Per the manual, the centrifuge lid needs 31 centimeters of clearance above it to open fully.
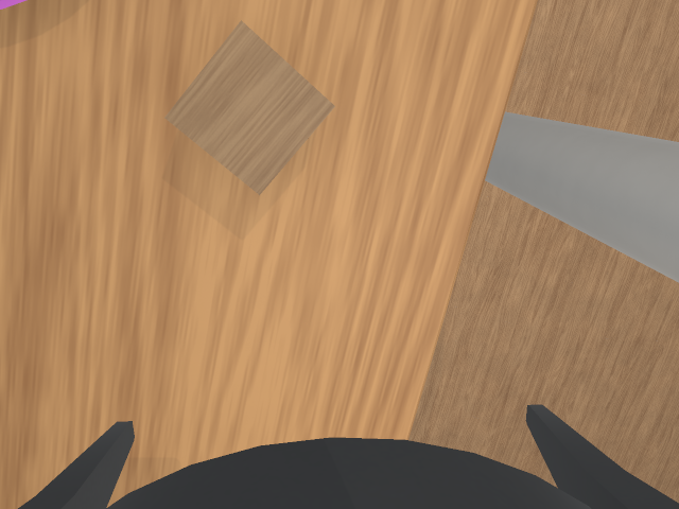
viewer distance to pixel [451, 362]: 118.4 centimeters
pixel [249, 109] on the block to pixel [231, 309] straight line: 13 centimeters
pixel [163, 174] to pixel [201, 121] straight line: 6.9 centimeters
